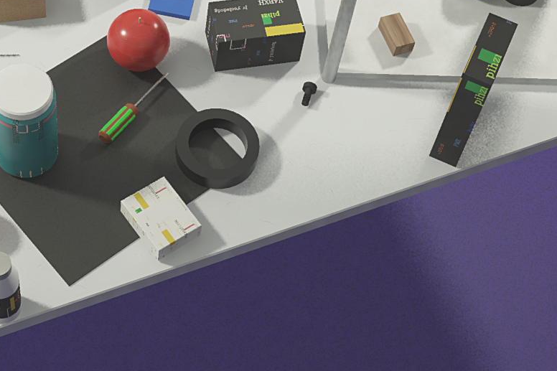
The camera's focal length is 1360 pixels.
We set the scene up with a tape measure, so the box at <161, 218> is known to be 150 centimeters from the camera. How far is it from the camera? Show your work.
Depth = 150.0 cm (your figure)
So the depth is 150.0 cm.
